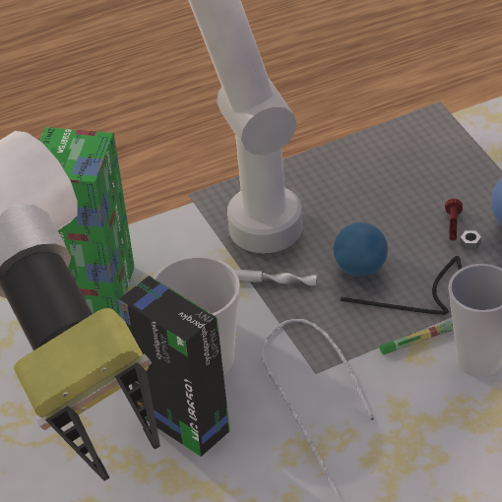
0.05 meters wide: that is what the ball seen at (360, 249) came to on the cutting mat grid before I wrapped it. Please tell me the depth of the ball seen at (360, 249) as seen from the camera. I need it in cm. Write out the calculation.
Physical span ≈ 5.0 cm (as stated)
Edge pixels: (341, 230), (379, 267)
Span in the image = √((379 − 341)² + (267 − 230)²) = 53 px
Focal length ≈ 1850 px
Depth = focal length × physical span / span in the image = 1850 × 5.0 / 53 = 174.5 cm
